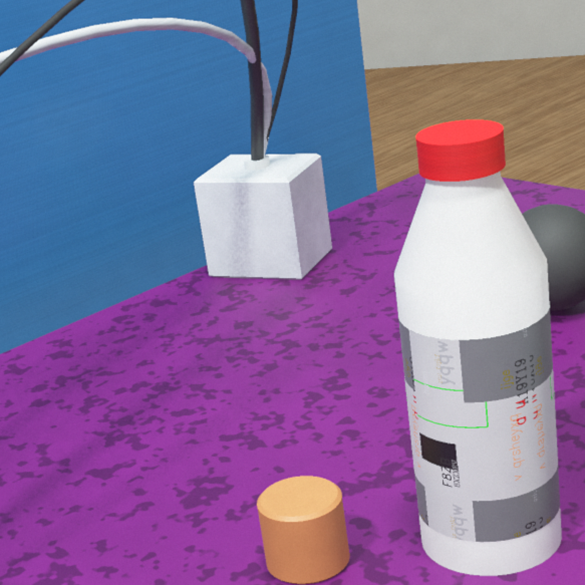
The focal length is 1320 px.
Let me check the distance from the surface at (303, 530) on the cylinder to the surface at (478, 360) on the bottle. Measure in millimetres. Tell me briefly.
It's about 95 mm.
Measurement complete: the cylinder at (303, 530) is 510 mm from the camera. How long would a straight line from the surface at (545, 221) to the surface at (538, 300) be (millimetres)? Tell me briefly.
I get 240 mm.
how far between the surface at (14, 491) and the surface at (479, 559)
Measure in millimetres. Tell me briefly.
It comes to 233 mm.
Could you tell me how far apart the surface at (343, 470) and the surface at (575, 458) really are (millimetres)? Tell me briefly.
It comes to 103 mm.
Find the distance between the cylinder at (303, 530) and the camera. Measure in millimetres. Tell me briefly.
Depth: 510 mm.
